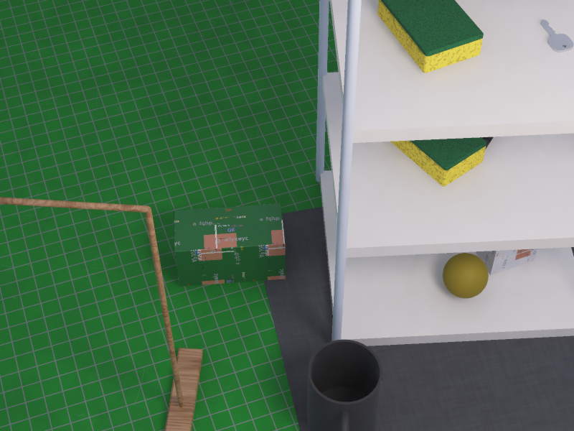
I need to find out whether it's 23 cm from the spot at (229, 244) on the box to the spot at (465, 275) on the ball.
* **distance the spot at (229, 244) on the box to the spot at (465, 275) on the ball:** 29 cm
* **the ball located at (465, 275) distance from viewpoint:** 131 cm
